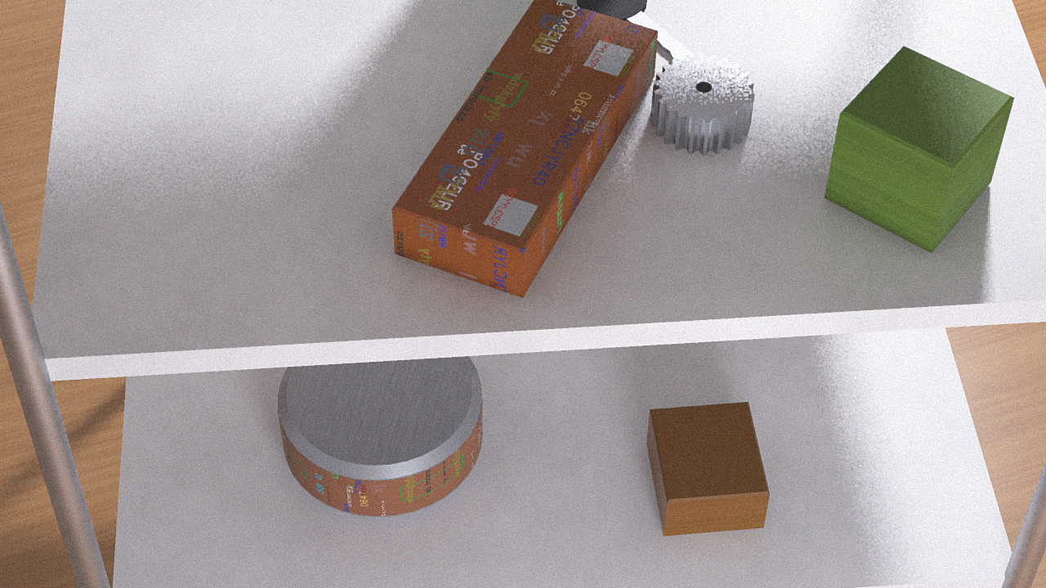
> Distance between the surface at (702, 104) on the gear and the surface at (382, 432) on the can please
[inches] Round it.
8
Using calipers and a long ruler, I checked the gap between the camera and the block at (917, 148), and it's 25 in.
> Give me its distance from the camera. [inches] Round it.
25
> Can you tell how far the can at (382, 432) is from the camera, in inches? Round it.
31
